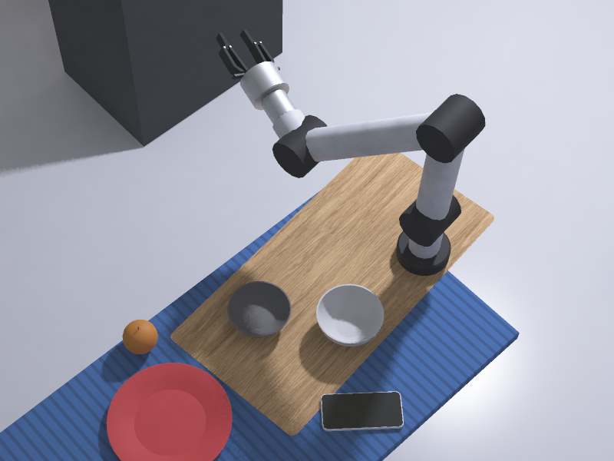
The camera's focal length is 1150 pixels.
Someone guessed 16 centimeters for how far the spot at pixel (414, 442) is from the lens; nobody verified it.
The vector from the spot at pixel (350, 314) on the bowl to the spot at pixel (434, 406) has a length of 26 centimeters.
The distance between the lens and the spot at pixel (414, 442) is 301 centimeters.
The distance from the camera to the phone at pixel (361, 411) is 228 centimeters.
